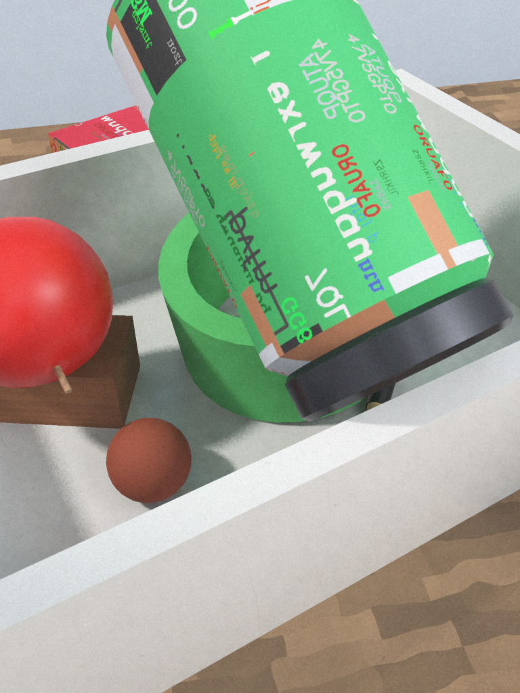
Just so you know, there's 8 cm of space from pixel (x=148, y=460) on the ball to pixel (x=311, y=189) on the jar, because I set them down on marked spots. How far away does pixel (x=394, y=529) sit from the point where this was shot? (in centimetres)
16.3
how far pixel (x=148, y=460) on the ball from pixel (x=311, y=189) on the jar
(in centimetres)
8
